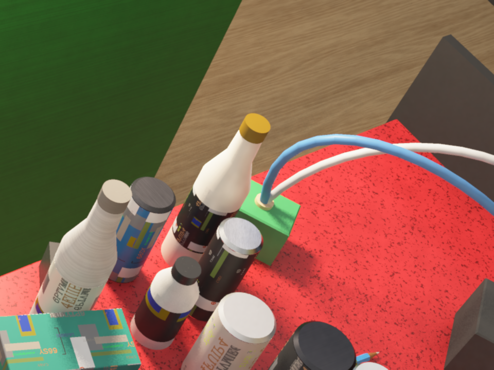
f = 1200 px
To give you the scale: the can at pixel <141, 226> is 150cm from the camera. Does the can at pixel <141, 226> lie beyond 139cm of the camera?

Yes

